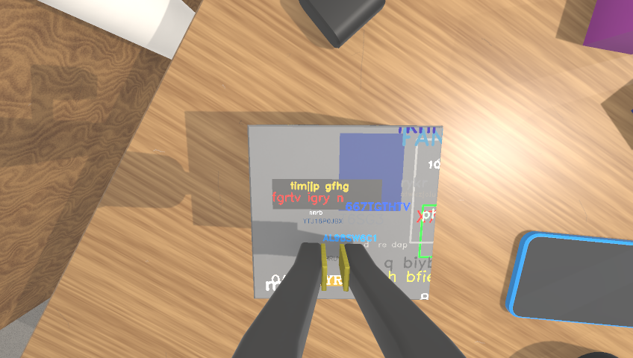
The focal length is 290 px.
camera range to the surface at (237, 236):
23 cm.
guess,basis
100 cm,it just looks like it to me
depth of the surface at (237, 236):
23 cm.
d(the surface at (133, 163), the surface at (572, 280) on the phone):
36 cm.
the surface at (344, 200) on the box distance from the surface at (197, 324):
20 cm.
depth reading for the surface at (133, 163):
22 cm.
